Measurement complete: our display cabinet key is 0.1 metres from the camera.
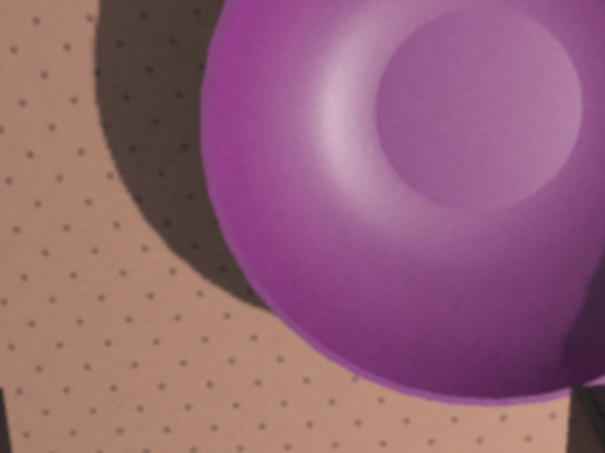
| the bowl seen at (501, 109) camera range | 0.294 metres |
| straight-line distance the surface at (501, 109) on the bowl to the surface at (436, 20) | 0.043 metres |
